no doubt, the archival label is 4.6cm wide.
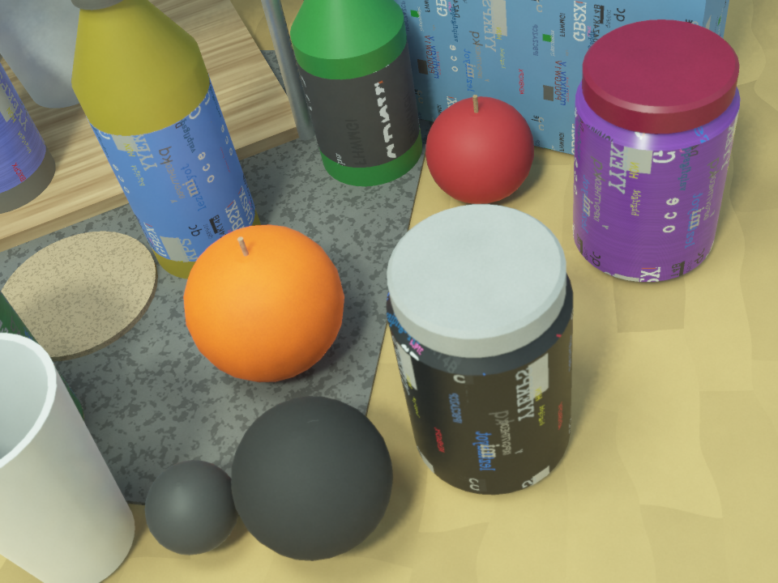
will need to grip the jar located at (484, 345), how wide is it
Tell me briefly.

Looks like 6.7cm.

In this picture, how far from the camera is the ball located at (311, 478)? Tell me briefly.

It's 34.6cm away.

